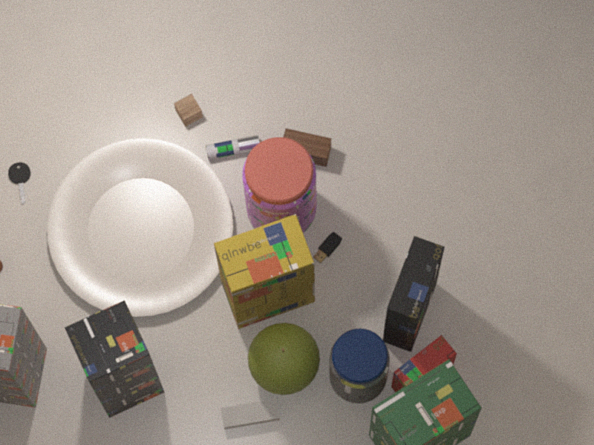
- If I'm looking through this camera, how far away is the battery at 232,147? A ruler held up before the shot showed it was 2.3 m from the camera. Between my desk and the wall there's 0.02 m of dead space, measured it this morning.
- 2.3 m.
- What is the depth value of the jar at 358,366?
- 2.13 m.
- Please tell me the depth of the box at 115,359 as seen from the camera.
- 2.04 m.
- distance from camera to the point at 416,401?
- 2.05 m.
